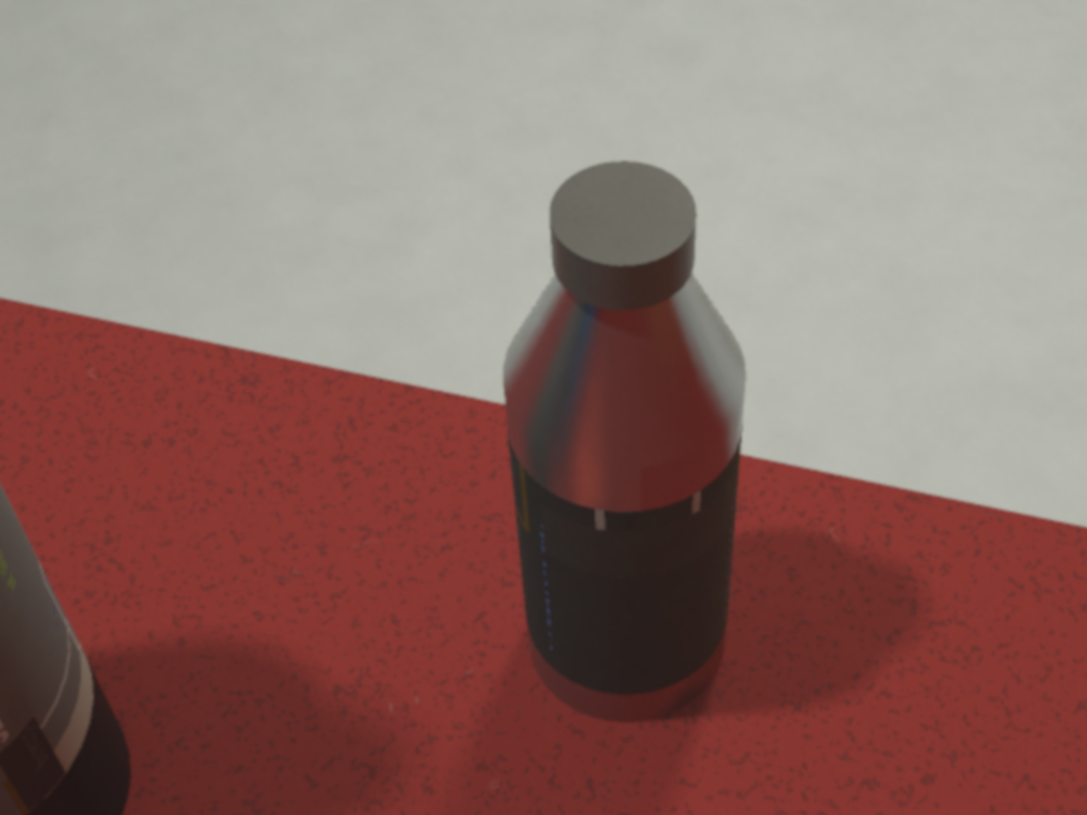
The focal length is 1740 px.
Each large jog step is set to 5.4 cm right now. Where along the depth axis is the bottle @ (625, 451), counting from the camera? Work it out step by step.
Actual size ≈ 5.2 cm
Opposite edges: (509, 441), (741, 441)
Apparent size = 741 − 509 = 232 px
Distance = focal length × actual size ÷ apparent size = 1740 × 5.2 ÷ 232 = 39.0 cm
